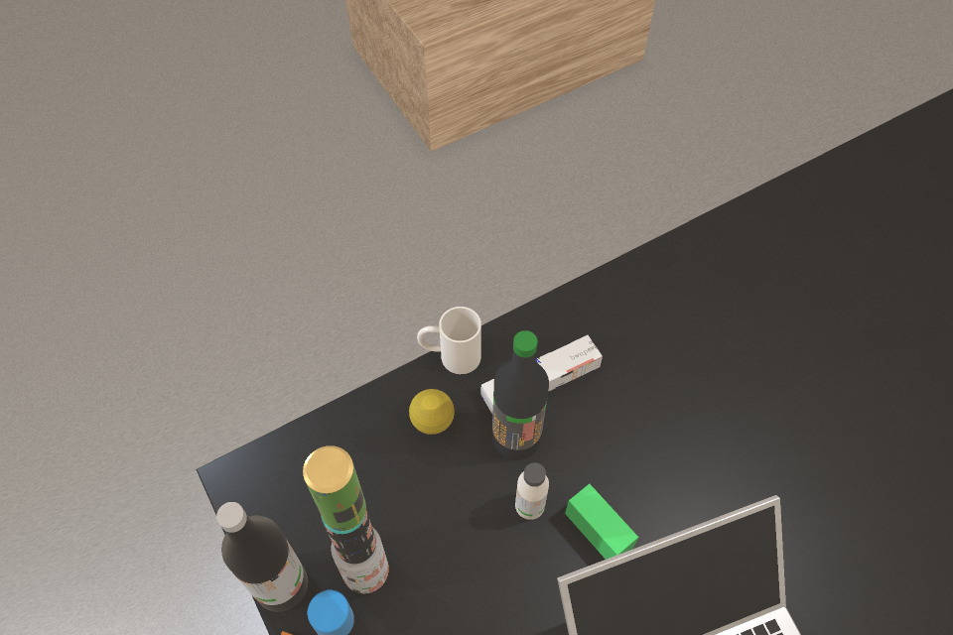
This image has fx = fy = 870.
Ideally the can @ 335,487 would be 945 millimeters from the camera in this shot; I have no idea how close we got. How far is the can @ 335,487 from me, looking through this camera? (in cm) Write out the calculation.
Physical size ≈ 4.8 cm
Endpoints: (313, 496), (357, 481)
Size in pixels = √((357 − 313)² + (496 − 481)²) = 46 px
Depth = focal length × physical size / size in pixels = 870 × 4.8 / 46 = 90.8 cm
